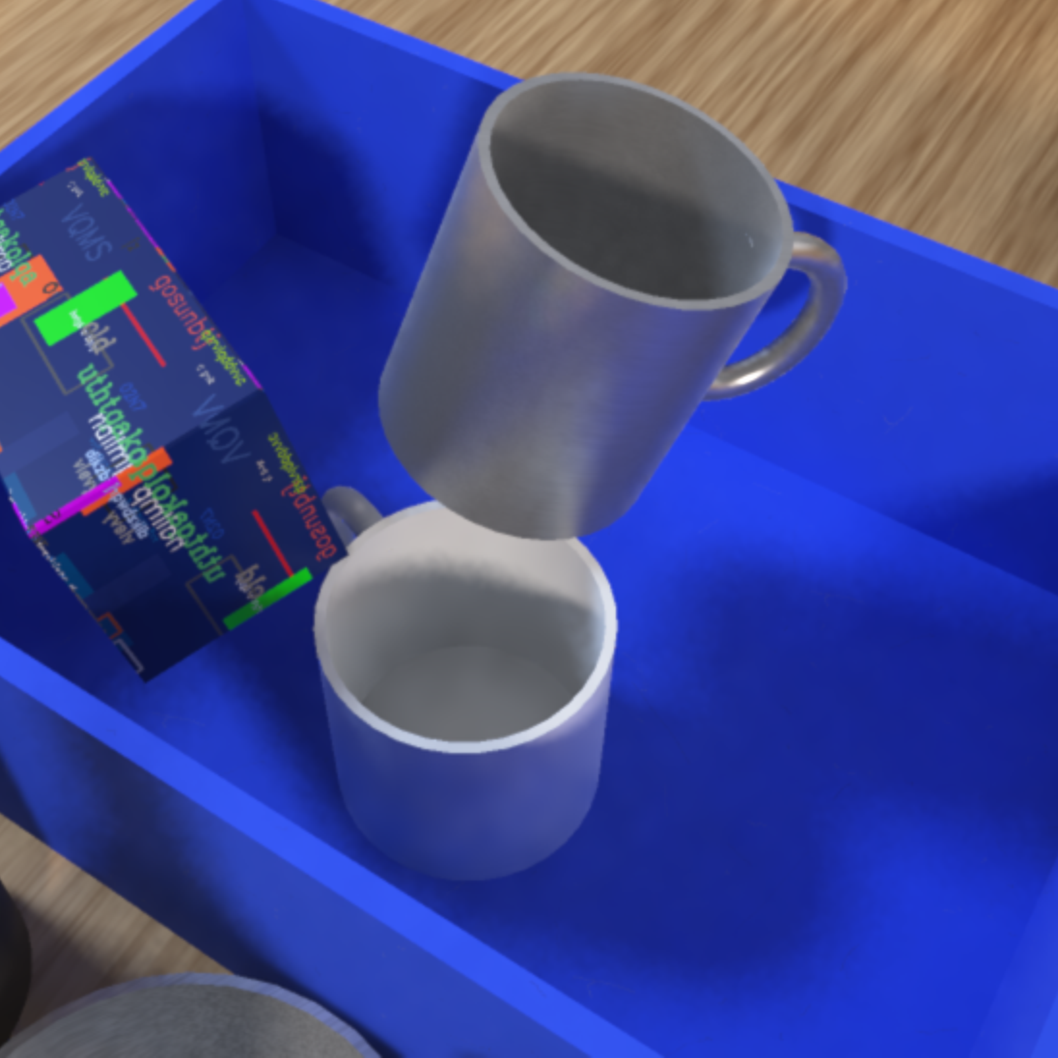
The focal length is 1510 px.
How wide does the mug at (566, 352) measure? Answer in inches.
Approx. 3.5 inches
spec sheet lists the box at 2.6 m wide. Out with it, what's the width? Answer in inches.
It looks closer to 2.6 inches, so I'd double-check that 2.6 m.
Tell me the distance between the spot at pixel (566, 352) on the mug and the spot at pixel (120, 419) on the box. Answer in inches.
Approx. 4.4 inches
